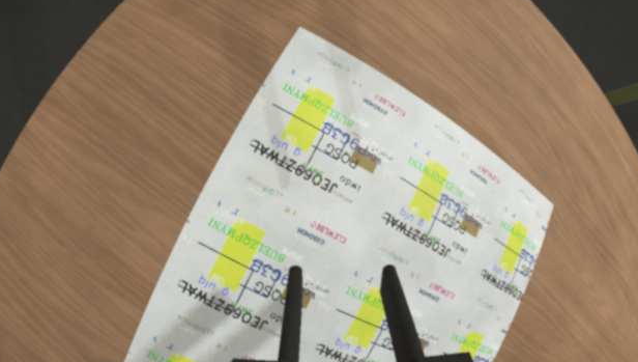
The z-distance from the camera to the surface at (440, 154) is 18.5 centimeters.
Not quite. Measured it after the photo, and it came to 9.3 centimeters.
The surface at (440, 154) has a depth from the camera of 9.3 centimeters.
